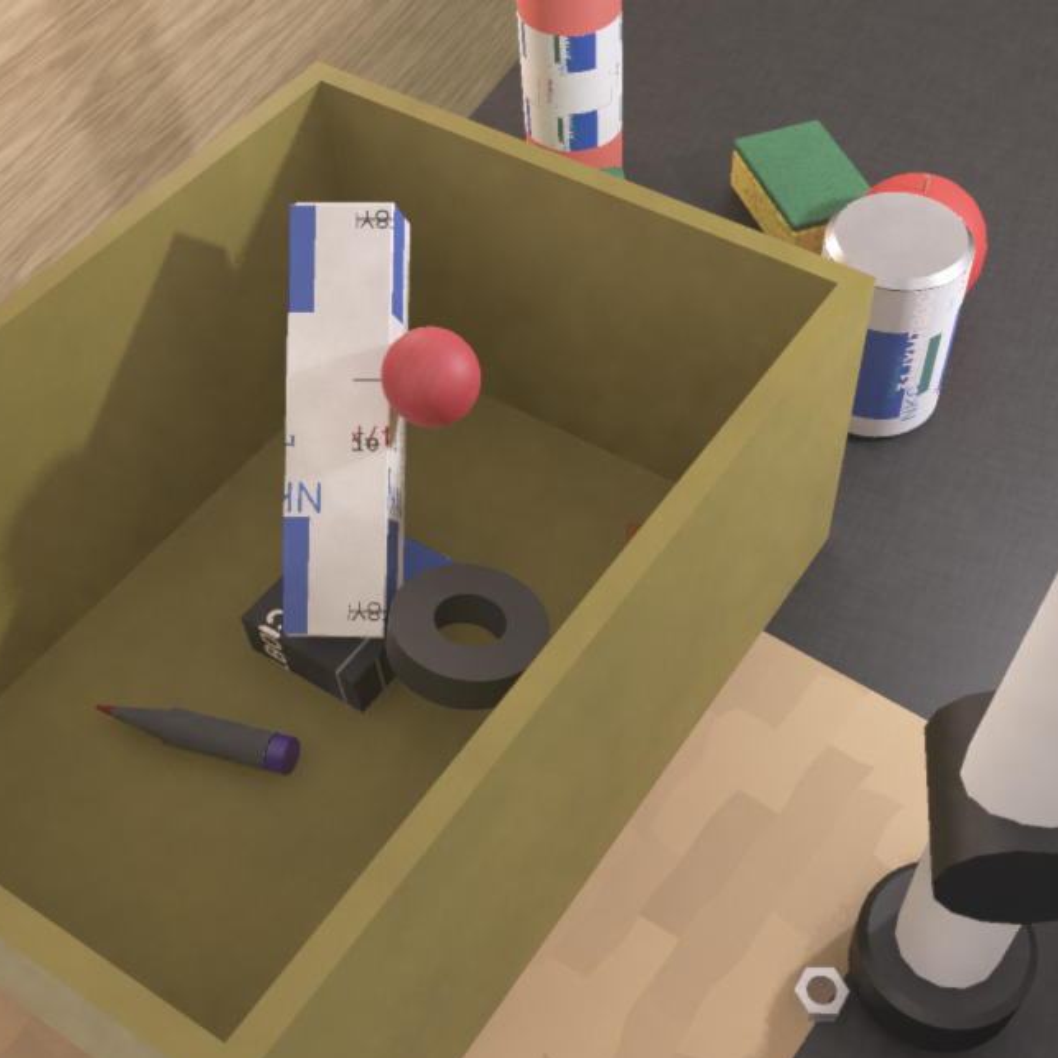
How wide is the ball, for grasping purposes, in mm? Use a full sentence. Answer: The width across the ball works out to 41 mm.
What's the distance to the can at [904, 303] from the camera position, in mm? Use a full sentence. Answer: The camera sees the can at [904, 303] at a depth of 665 mm.
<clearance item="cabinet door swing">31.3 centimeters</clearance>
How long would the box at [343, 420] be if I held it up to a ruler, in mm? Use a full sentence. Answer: The true length of the box at [343, 420], not its pixel size, is 190 mm.
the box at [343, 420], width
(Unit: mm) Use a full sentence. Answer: Edge to edge, the box at [343, 420] spans 52 mm.
